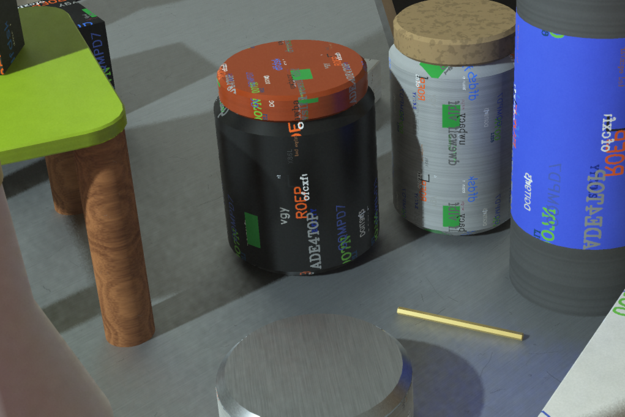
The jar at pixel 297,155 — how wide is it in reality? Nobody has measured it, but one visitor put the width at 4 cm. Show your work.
Depth: about 60.3 cm
Opposite edges: (219, 160), (376, 154)
Apparent size = sqrt((376 - 219)^2 + (160 - 154)^2) = 157 px
Focal length: about 1130 px
Actual size = depth * apparent size / focal length = 60.3 * 157 / 1130 = 8.4 cm
